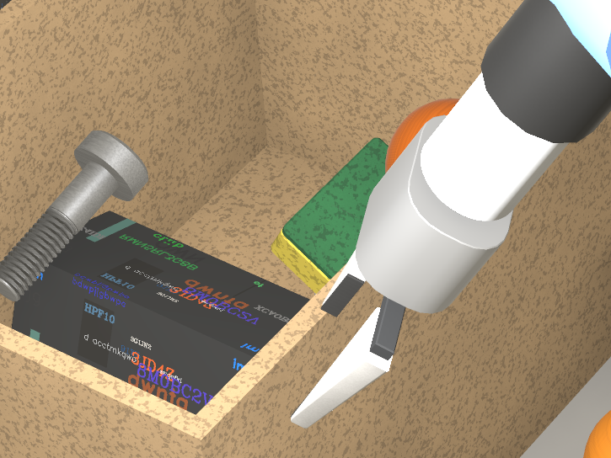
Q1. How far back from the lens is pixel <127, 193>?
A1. Approximately 1.84 m

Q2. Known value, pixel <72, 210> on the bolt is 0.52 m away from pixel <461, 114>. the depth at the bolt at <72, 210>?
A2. Approximately 1.83 m

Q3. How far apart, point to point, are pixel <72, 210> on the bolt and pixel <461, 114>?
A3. 0.52 m

